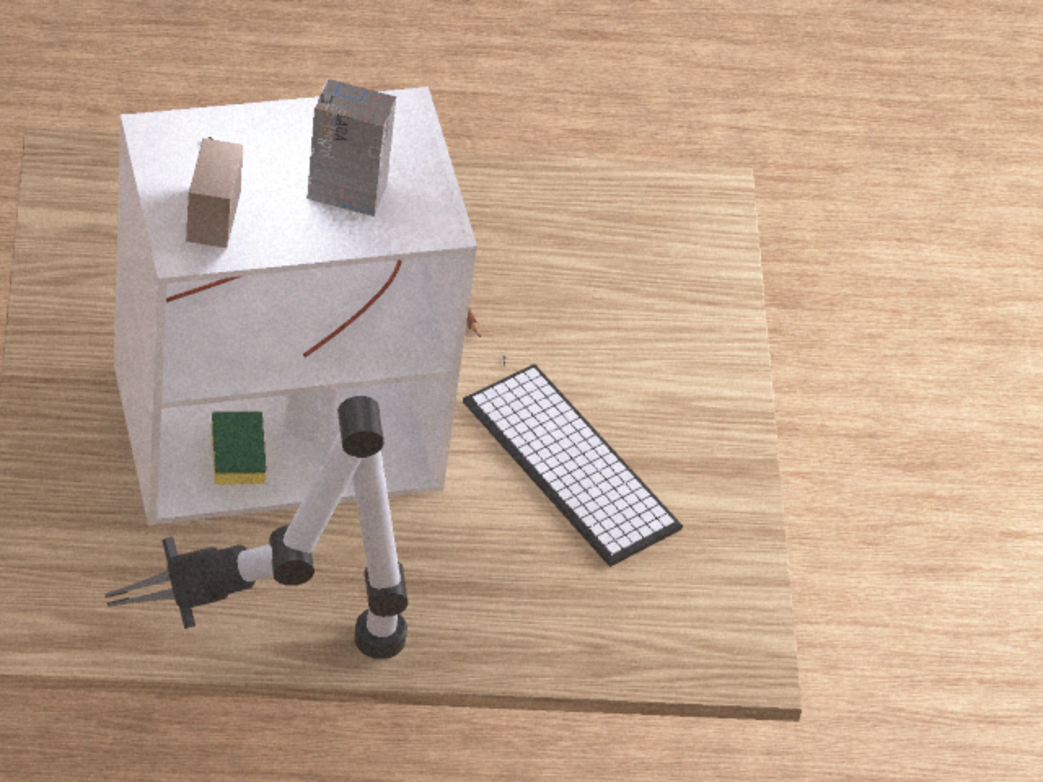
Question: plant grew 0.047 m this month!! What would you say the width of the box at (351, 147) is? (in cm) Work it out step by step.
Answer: Depth ≈ 464.5 cm
Opposite edges: (312, 143), (389, 151)
Size in the image = √((389 − 312)² + (151 − 143)²) = 77 px
Focal length ≈ 3560 px
Physical size = depth × size in the image ÷ focal length = 464.5 × 77 ÷ 3560 = 10.0 cm
